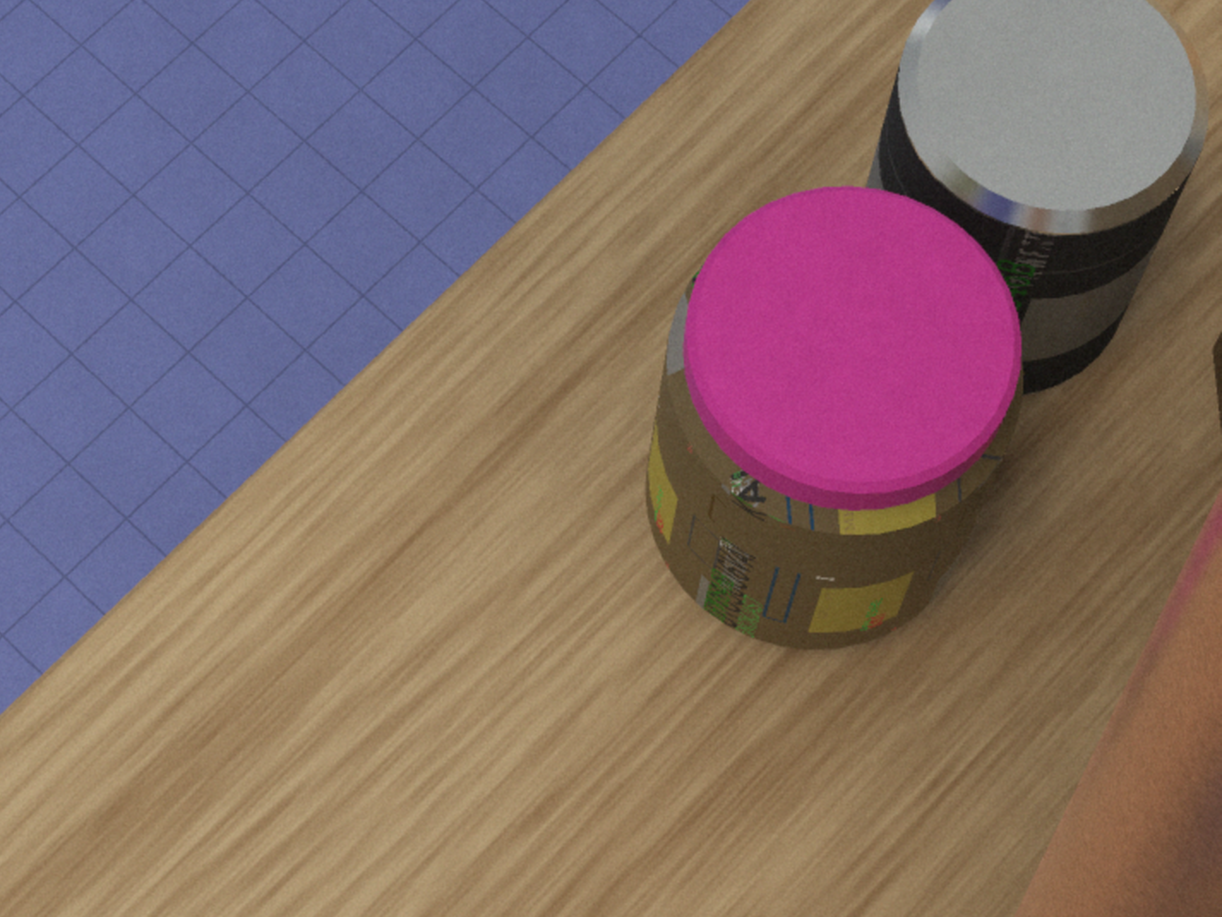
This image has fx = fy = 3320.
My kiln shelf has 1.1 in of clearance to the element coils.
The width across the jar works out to 3 in.
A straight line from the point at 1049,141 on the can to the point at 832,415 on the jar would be 4 in long.
